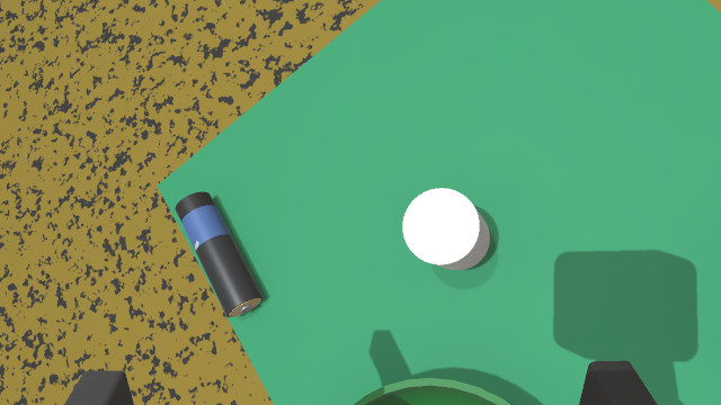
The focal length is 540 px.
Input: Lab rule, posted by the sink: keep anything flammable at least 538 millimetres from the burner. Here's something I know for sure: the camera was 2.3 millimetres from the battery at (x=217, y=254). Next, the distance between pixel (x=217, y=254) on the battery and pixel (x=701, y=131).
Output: 242 millimetres.
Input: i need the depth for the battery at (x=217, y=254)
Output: That 2.3 millimetres doesn't fit this picture. I'd estimate 287 millimetres.
